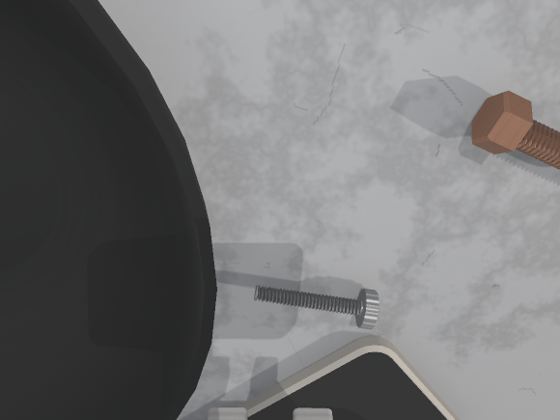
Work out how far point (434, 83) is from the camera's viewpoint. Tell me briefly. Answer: Somewhere near 15.6 cm.
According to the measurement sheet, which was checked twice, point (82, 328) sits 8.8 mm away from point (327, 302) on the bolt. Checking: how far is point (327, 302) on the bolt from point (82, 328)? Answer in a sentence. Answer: About 8.8 cm, going by the photo. Is 8.8 mm a typo?
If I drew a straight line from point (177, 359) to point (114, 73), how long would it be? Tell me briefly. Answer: Somewhere around 8 cm.
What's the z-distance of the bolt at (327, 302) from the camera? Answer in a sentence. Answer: It's 18.4 cm away.
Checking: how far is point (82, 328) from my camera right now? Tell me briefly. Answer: Estimated at 18 cm.
